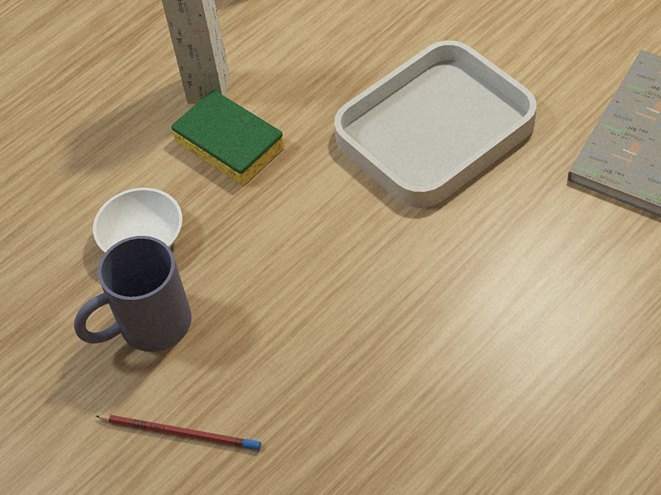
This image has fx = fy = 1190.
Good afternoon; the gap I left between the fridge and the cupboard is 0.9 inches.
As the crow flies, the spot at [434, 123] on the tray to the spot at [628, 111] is 7.5 inches.
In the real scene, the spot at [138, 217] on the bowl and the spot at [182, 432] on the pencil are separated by 9.5 inches, point to point.
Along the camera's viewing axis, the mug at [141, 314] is 40.1 inches out.
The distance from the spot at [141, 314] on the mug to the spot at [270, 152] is 9.5 inches.
